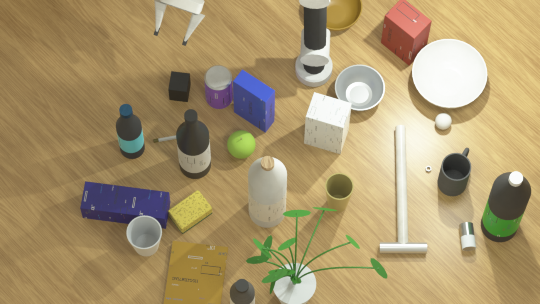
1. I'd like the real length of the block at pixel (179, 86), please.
~0.2 ft
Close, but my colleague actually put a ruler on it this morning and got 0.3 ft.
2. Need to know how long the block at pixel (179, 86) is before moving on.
0.3 ft
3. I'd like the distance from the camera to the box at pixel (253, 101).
~18 ft
